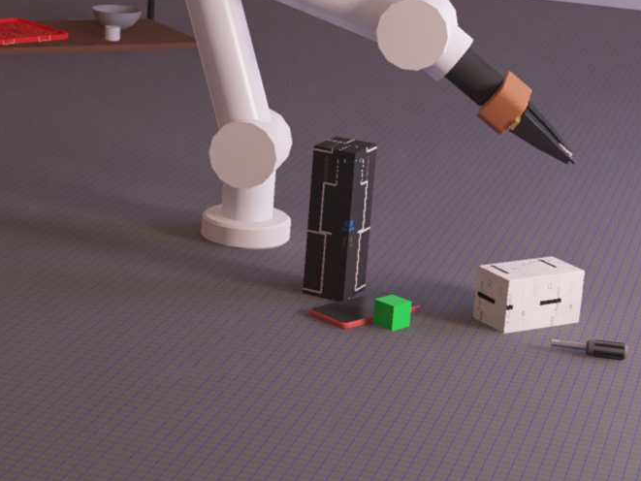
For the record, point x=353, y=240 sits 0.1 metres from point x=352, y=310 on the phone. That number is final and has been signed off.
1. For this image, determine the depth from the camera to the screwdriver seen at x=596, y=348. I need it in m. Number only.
2.23
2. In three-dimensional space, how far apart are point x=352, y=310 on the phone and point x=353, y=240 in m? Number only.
0.1
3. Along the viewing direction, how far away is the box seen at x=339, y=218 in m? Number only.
2.34
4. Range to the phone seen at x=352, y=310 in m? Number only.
2.31
